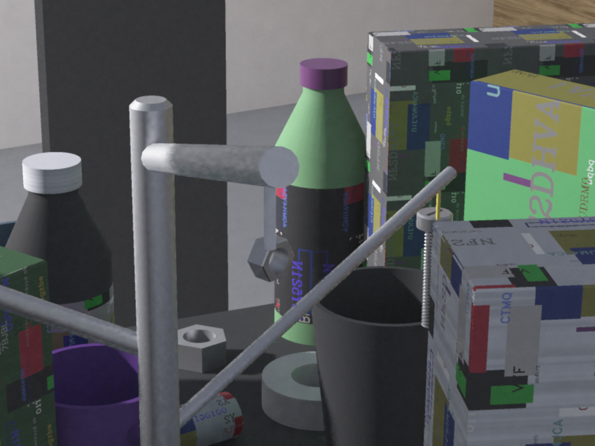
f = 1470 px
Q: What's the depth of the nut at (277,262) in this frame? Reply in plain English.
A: Seen from the camera, the nut at (277,262) lies at a depth of 353 mm.
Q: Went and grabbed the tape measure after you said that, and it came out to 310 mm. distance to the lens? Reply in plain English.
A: Measured from the camera, the nut at (277,262) is 310 mm away.
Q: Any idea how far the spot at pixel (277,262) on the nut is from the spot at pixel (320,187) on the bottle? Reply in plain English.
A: The direct distance between the spot at pixel (277,262) on the nut and the spot at pixel (320,187) on the bottle works out to 490 mm.
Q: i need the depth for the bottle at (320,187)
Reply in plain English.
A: The range from the camera to the bottle at (320,187) is 799 mm.
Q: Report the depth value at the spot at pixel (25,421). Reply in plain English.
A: The spot at pixel (25,421) is at a depth of 569 mm.
